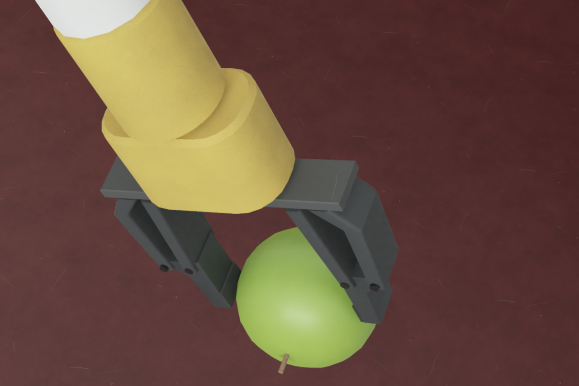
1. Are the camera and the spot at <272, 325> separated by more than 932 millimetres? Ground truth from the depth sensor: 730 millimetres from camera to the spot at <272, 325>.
No.
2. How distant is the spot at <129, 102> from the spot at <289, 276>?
A string stretched from the spot at <289, 276> to the spot at <129, 102> would measure 183 millimetres.
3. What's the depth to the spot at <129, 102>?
The depth of the spot at <129, 102> is 585 millimetres.
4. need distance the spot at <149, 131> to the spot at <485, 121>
In the real scene, the spot at <149, 131> and the spot at <485, 121> are separated by 1991 millimetres, point to point.
